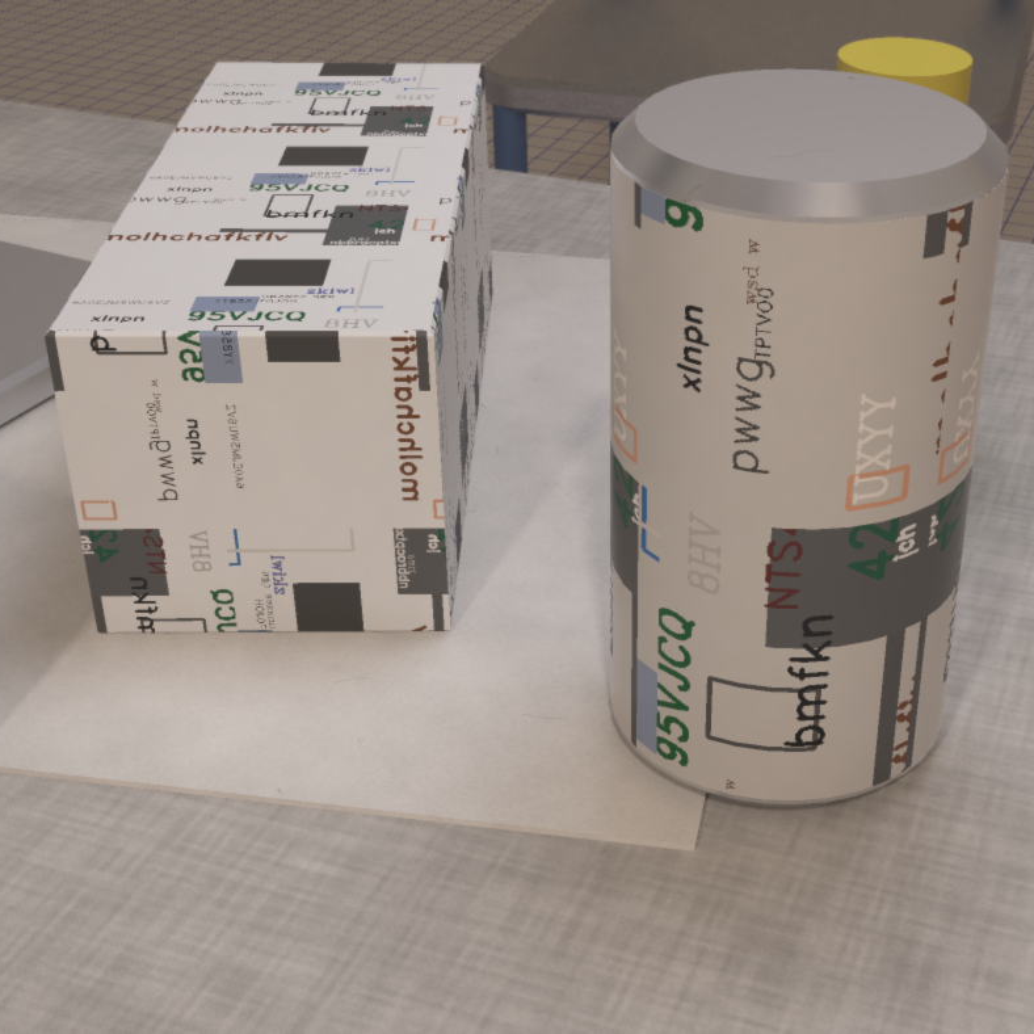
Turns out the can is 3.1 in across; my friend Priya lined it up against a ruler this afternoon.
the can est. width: 3.1 in
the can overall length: 6.5 in
